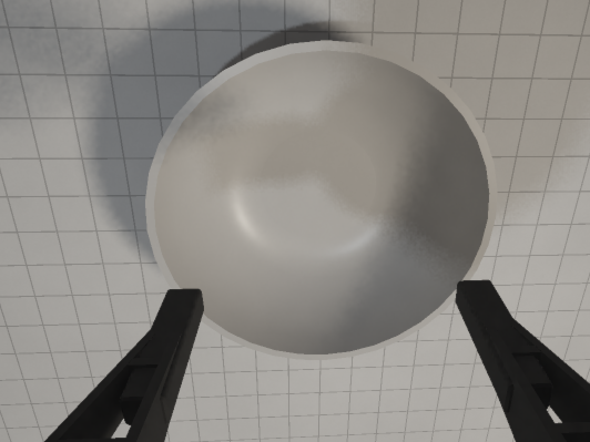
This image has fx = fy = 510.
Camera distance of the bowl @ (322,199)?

22.3 centimetres.

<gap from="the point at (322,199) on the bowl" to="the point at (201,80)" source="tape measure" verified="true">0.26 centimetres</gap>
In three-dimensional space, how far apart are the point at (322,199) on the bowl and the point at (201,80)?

Roughly 7 centimetres. The 0.26 centimetres figure must have the wrong number or unit.

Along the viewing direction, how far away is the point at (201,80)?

20.4 centimetres.

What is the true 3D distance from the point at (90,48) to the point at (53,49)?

1.3 centimetres.

